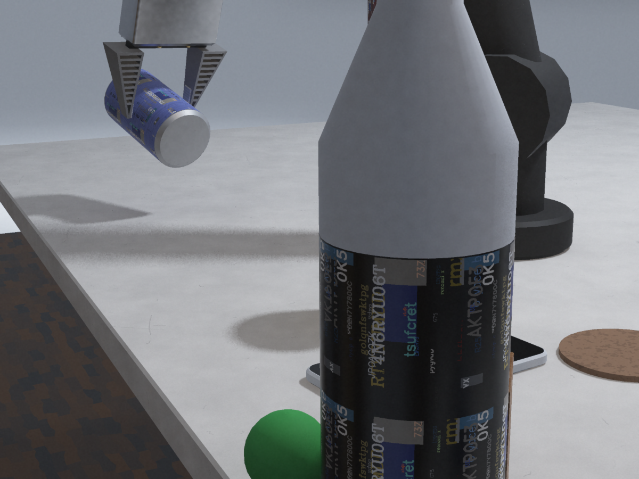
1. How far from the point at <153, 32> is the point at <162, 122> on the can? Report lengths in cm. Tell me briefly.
8.9 cm
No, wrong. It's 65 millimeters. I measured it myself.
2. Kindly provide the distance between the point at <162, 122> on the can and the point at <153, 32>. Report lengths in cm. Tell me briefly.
The stated value is 6.5 cm.
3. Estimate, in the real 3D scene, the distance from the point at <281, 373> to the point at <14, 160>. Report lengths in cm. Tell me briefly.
It comes to 64.5 cm.
